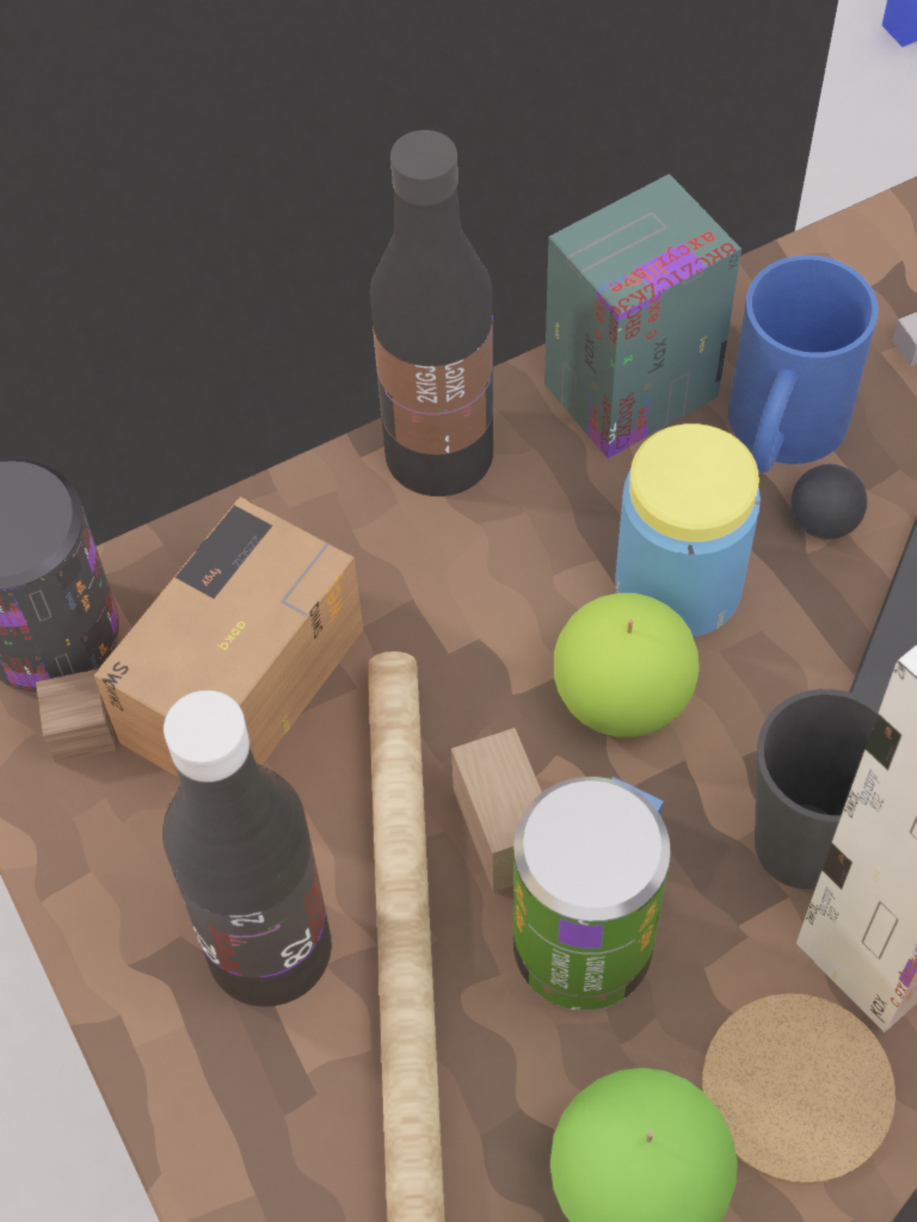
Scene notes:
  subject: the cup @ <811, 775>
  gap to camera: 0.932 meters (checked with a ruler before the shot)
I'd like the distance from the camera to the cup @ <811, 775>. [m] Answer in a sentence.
The distance from the camera to the cup @ <811, 775> is 0.932 meters.
